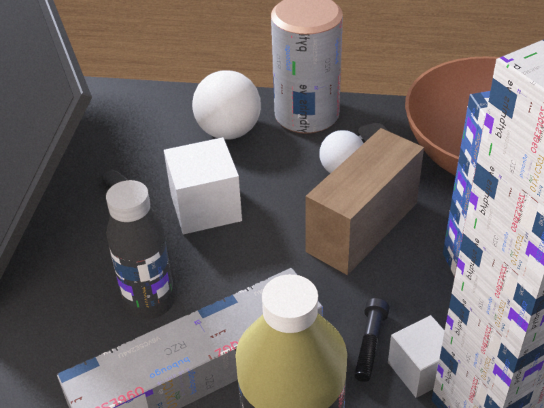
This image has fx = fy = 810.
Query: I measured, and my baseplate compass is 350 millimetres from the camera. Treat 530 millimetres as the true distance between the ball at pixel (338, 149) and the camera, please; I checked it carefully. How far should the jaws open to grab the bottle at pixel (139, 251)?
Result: 29 millimetres
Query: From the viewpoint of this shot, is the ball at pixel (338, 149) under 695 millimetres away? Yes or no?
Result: yes
